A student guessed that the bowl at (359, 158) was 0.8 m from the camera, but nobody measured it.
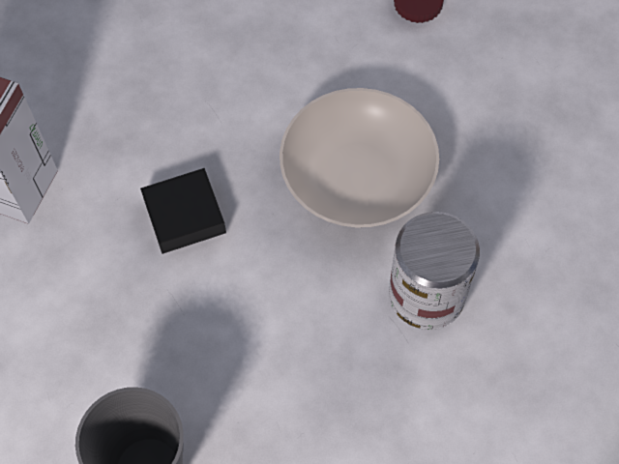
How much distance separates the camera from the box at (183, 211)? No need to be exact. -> Around 1.07 m.
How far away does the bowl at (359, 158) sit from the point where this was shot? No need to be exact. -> Around 1.12 m.
